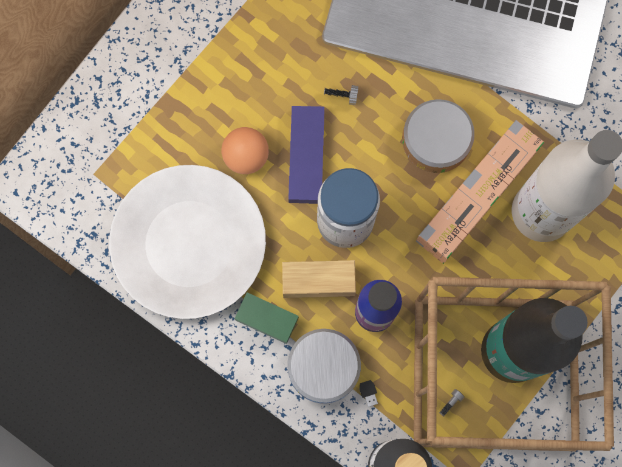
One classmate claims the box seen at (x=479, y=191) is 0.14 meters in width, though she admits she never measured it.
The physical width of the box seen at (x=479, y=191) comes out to 0.04 meters.
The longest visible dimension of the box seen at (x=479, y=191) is 0.19 meters.
